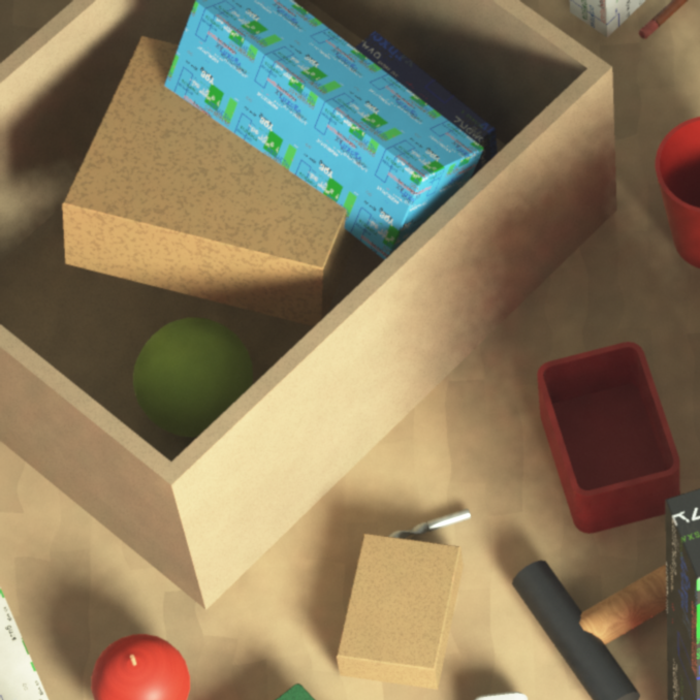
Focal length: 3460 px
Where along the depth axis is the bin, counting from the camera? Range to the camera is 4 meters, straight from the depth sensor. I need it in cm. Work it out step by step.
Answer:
Distance ≈ 400.0 cm (given)
So the depth is 400.0 cm.
